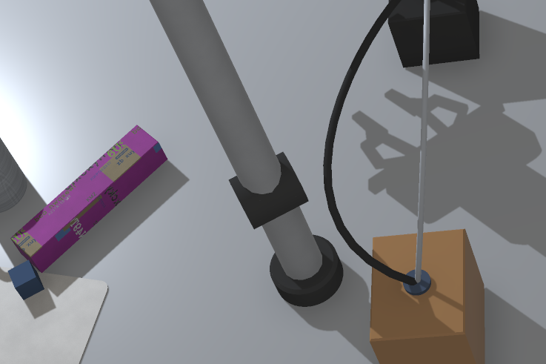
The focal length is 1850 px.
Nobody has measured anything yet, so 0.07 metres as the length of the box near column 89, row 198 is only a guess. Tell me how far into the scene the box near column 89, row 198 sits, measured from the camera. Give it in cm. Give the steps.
Physical span: about 21.0 cm
Edge pixels: (24, 256), (154, 139)
Span in the image = sqrt((154 - 24)^2 + (256 - 139)^2) = 175 px
Depth = focal length * physical span / span in the image = 1850 * 21.0 / 175 = 222.0 cm
